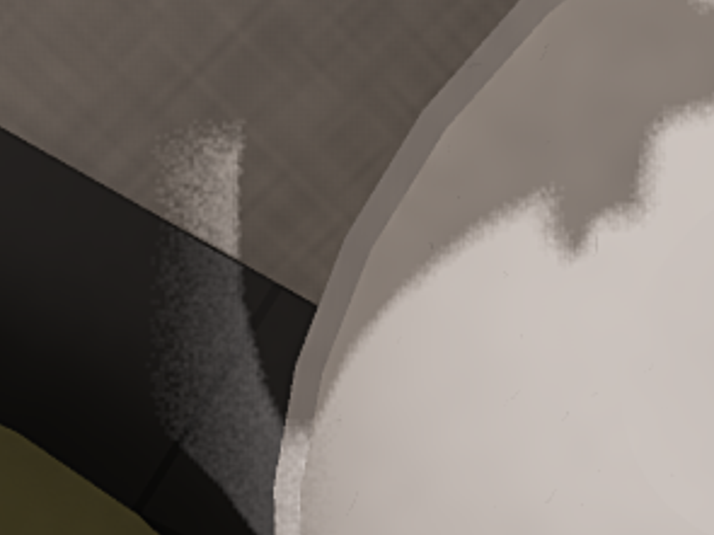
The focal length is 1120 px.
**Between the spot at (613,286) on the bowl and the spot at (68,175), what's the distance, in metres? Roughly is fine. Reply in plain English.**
Just about 0.08 m.

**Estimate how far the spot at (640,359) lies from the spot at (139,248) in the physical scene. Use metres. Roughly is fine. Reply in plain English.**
approx 0.08 m

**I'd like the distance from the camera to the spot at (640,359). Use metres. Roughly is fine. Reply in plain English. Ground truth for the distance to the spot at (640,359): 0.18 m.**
That's 0.18 m.

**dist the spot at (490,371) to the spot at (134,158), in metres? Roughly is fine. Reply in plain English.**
0.06 m

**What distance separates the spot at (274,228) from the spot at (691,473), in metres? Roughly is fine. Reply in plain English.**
I get 0.08 m.

